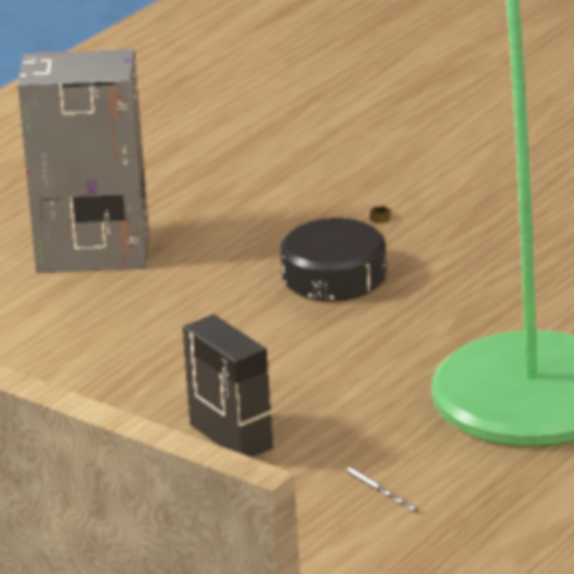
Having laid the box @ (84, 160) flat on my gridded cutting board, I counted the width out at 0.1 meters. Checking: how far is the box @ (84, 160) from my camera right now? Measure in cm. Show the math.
Real size ≈ 10.0 cm (your figure)
Edges: (26, 166), (142, 156)
Size in the image = √((142 - 26)² + (166 - 156)²) = 116 px
Focal length ≈ 3200 px
Depth = focal length × real size / size in the image = 3200 × 10.0 / 116 = 275.9 cm
